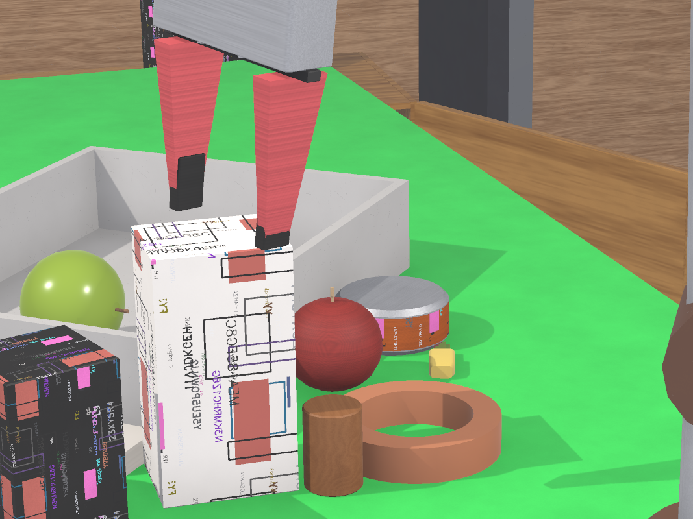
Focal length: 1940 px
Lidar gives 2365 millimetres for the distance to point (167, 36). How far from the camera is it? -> 2365 millimetres
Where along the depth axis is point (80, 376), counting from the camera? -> about 1074 millimetres
